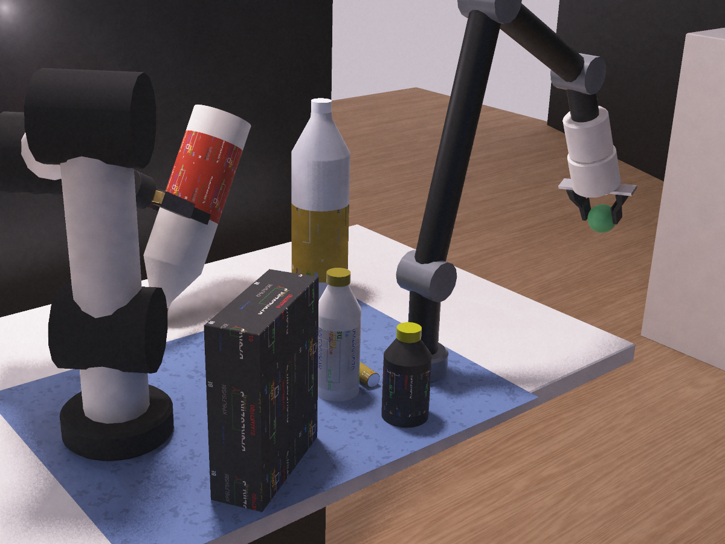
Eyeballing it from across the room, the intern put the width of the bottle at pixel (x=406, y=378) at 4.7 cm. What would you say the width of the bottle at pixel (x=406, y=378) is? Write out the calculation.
Depth ≈ 117.9 cm
Opposite edges: (383, 373), (430, 376)
Apparent span = sqrt((430 - 383)^2 + (376 - 373)^2) = 47 px
Focal length ≈ 980 px
Physical span = depth * apparent span / focal length = 117.9 * 47 / 980 = 5.7 cm
